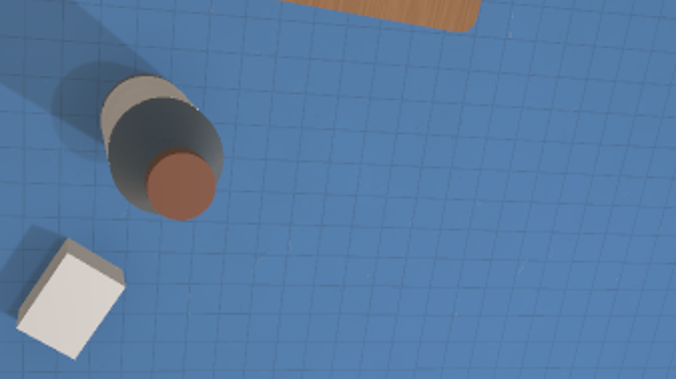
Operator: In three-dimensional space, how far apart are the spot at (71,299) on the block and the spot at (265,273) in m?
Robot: 0.14
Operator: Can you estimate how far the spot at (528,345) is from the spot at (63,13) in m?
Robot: 0.428
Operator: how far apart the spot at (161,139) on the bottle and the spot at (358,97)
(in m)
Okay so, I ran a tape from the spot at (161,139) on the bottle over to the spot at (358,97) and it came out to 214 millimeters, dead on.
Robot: 0.214
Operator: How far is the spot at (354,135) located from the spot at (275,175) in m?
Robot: 0.06
